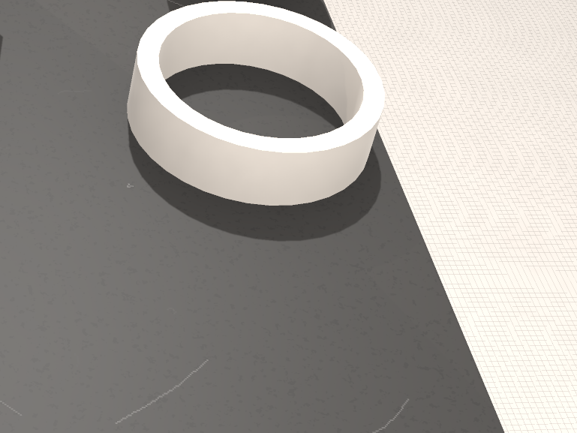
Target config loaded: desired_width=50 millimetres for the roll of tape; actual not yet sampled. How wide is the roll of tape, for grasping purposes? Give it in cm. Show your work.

Distance ≈ 57.0 cm
Edges: (134, 66), (373, 140)
Span in pixels = √((373 − 134)² + (140 − 66)²) = 250 px
Focal length ≈ 1600 px
True span = distance × span in pixels / focal length = 57.0 × 250 / 1600 = 8.9 cm
